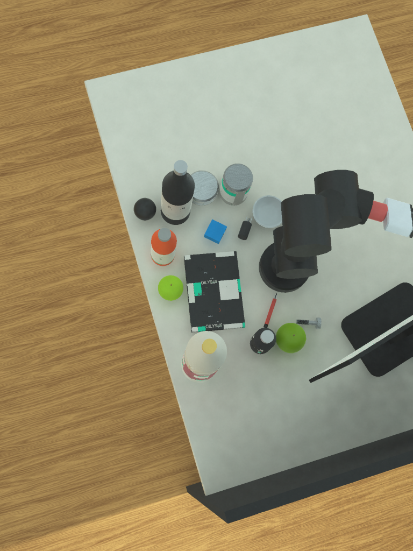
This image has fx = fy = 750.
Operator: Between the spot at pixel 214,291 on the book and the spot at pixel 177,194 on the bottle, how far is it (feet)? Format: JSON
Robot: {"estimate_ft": 0.9}
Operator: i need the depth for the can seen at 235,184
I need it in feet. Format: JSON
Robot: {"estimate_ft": 6.1}
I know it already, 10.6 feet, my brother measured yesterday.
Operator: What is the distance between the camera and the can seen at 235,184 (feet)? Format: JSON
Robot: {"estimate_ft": 10.6}
